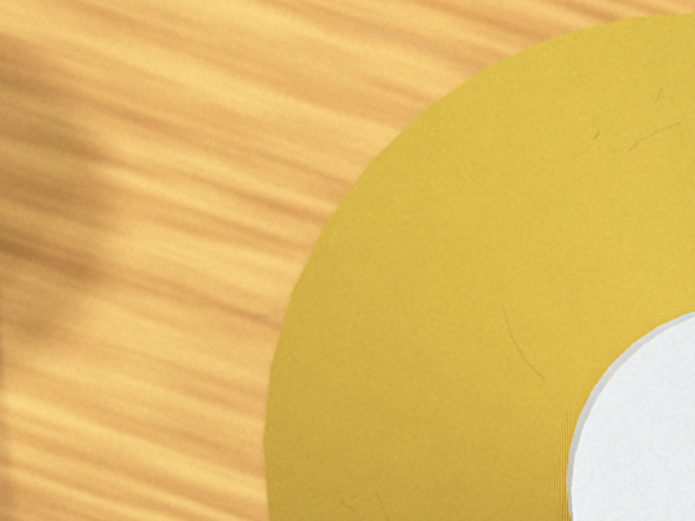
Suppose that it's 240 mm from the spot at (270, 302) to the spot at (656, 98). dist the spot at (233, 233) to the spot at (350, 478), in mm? Approximately 237 mm.
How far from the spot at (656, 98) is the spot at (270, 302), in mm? 240 mm.
